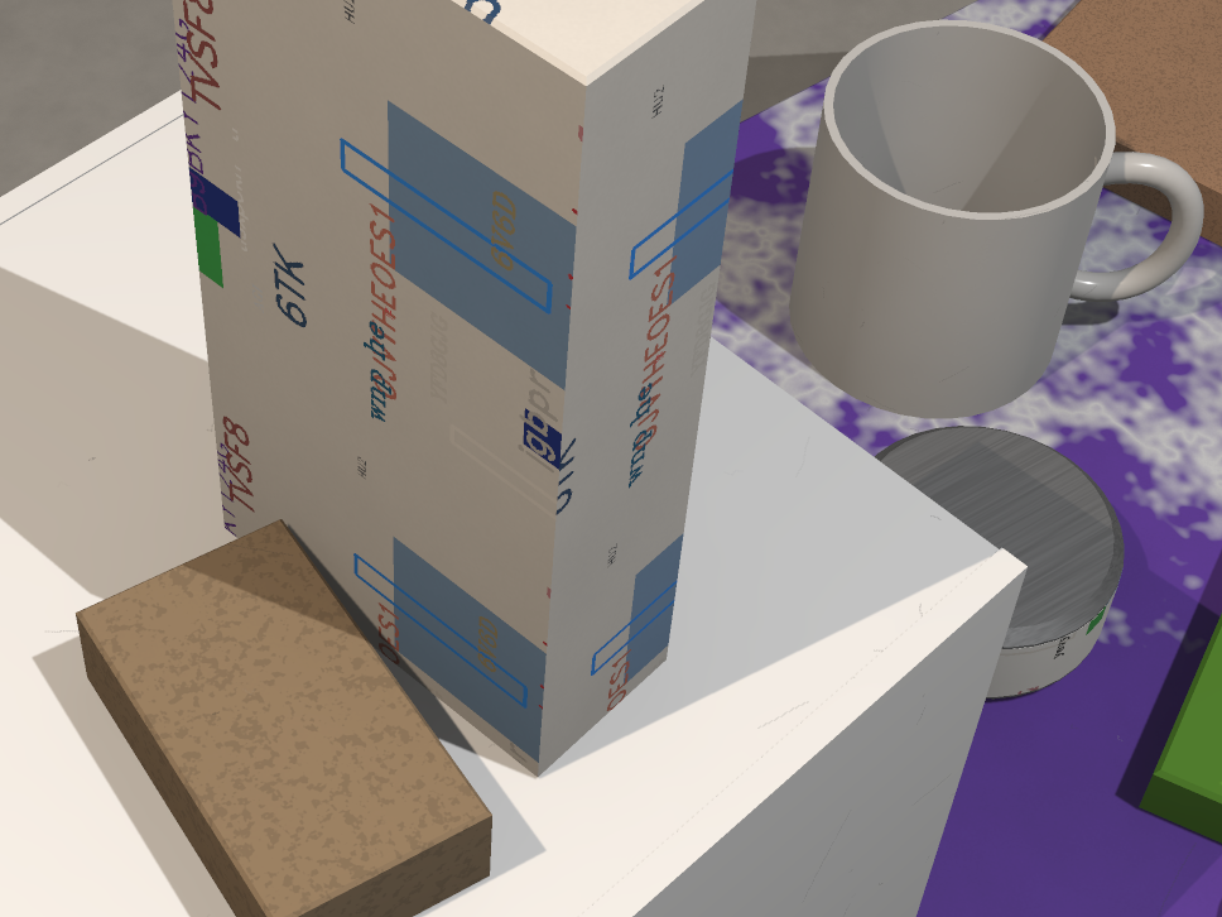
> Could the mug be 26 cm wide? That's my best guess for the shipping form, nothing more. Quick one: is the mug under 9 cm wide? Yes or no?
No
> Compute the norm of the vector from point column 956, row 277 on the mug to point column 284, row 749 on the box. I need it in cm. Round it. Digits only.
38
